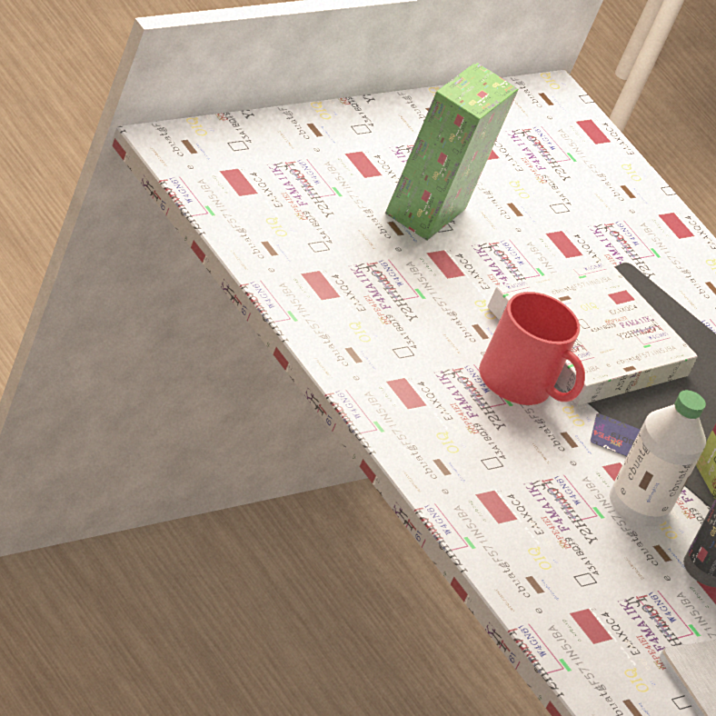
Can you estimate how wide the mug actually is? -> roughly 0.4 ft
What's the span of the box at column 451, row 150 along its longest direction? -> roughly 0.7 ft
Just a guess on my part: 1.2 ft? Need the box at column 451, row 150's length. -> roughly 0.7 ft
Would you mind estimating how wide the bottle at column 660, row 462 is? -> roughly 0.2 ft
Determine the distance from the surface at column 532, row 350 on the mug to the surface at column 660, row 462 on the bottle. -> roughly 0.7 ft
